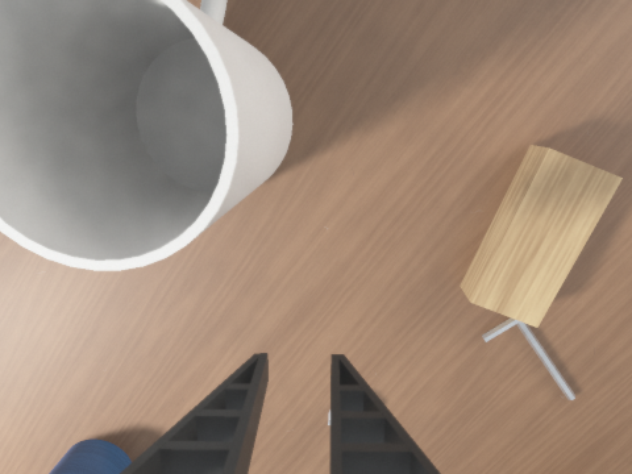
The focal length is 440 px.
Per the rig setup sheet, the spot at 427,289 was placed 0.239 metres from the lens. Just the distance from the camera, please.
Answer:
It's 0.239 metres, as stated.
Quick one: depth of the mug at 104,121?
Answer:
The camera is 0.193 metres from the mug at 104,121.
